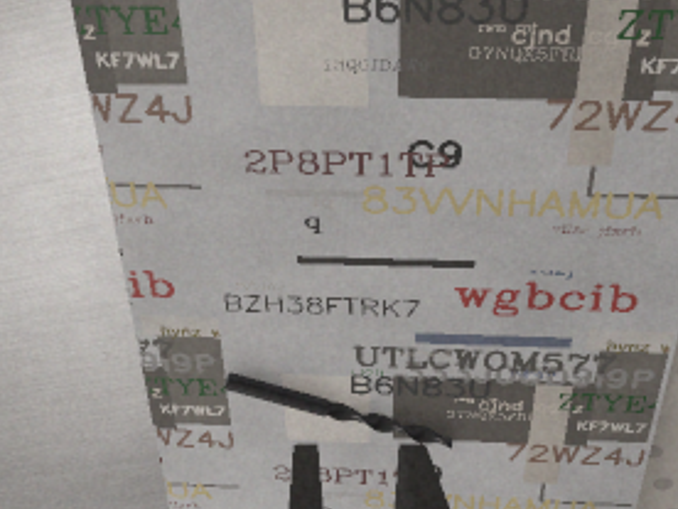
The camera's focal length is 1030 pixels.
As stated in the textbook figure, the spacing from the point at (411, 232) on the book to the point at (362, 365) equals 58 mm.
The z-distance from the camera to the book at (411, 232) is 293 mm.
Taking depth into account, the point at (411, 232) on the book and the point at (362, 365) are 58 mm apart.
